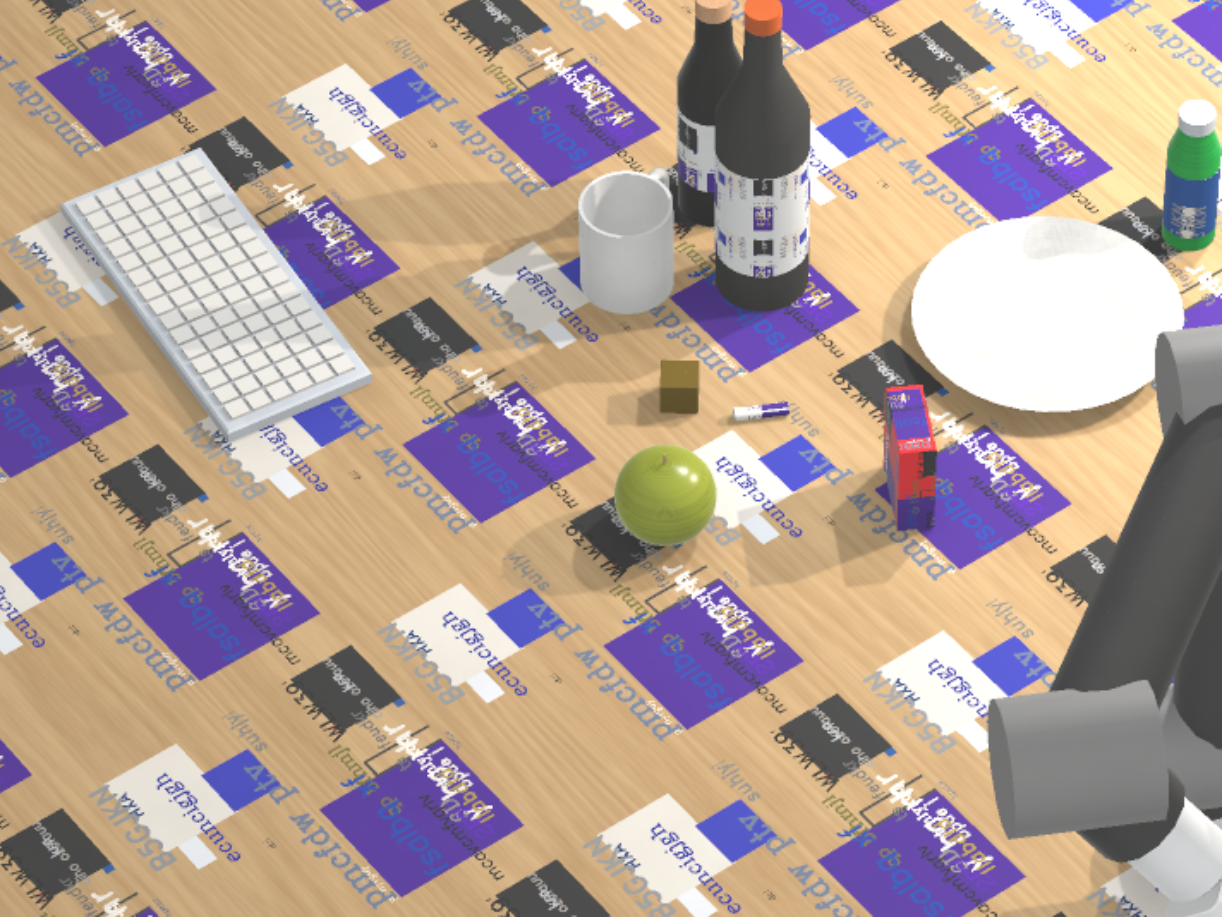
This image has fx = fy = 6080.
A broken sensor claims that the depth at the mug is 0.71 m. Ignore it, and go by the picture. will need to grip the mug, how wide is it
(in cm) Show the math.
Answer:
Depth ≈ 488.3 cm
Opposite edges: (581, 242), (672, 239)
Apparent size = √((672 - 581)² + (242 - 239)²) = 91 px
True size = depth × apparent size / focal length = 488.3 × 91 / 6080 = 7.3 cm
